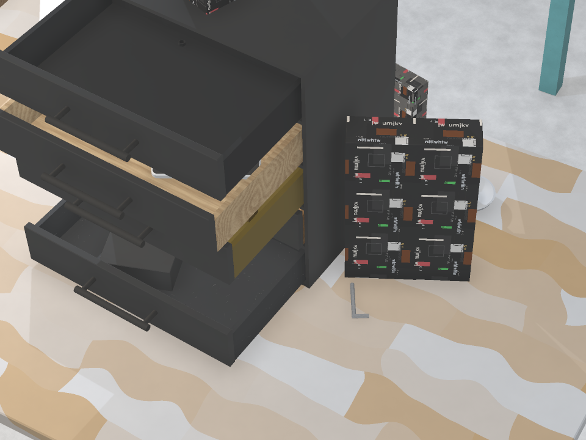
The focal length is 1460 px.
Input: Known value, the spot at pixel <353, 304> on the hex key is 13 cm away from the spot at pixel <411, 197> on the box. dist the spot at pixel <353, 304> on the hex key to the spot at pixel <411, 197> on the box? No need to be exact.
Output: 13 cm.
